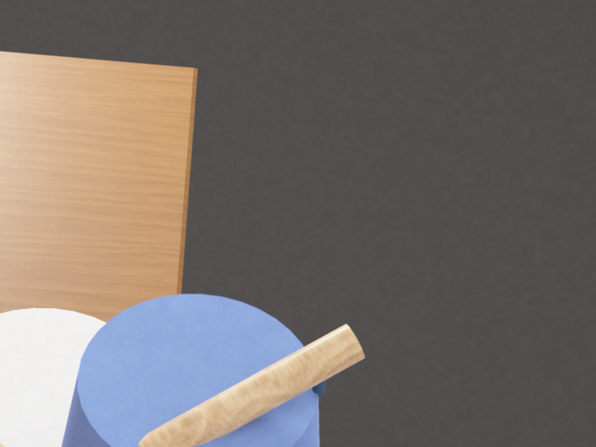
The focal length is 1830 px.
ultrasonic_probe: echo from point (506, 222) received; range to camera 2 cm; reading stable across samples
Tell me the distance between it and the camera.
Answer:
It looks closer to 1.953 m, so I'd double-check that 2 cm.
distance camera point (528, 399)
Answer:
Approx. 1.777 m
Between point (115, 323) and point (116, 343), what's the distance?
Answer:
Approx. 0.006 m
